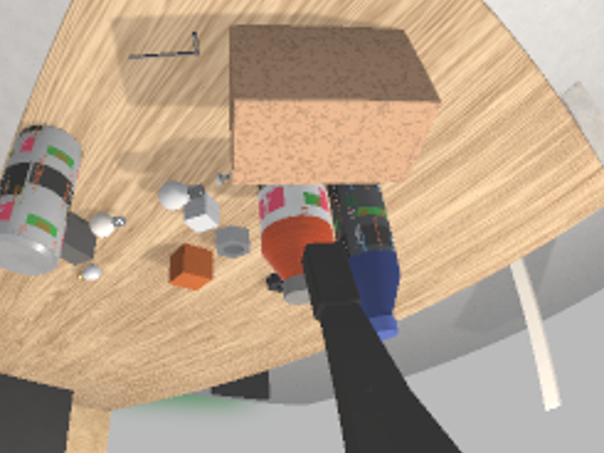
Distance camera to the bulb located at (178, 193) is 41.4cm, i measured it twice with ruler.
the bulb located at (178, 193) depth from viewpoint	41.4cm
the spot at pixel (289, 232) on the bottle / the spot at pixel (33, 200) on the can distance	20cm
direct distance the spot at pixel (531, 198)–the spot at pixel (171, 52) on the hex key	48.6cm
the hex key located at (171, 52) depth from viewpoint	29.9cm
